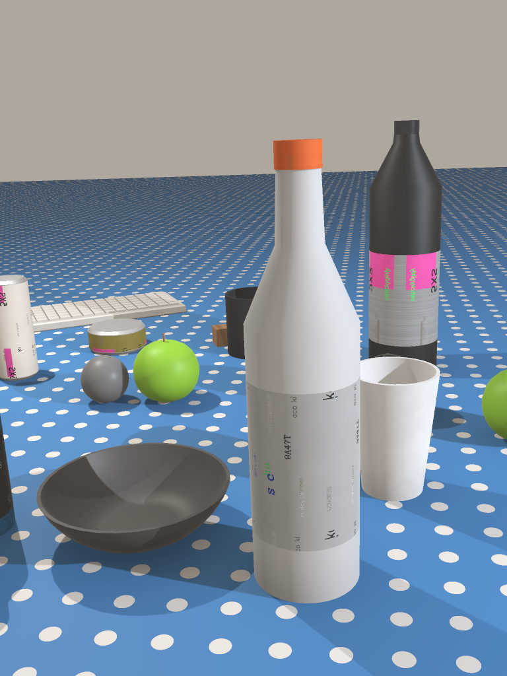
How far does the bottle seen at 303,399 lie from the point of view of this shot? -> ~45 cm
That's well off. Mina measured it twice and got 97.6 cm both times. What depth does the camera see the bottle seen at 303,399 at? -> 97.6 cm
